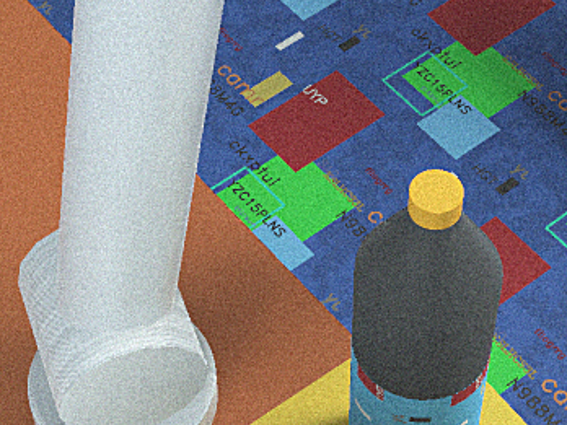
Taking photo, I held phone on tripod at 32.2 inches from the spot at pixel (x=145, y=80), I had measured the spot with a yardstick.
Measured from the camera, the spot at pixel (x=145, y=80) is 32.2 inches away.
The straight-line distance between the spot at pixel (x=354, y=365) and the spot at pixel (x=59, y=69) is 17.6 inches.
